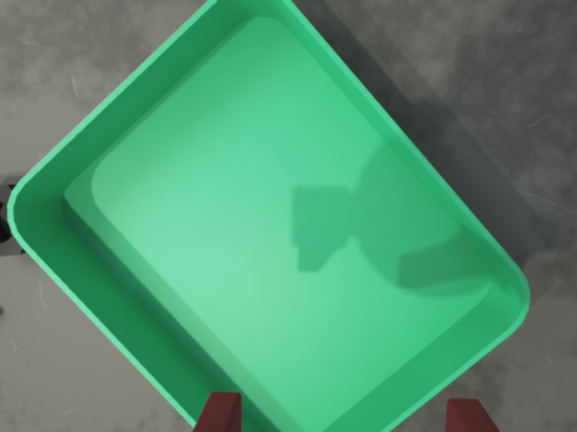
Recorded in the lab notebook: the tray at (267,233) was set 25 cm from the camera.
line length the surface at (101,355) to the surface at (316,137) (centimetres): 18.7
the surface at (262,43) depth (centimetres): 23.9
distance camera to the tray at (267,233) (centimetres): 25
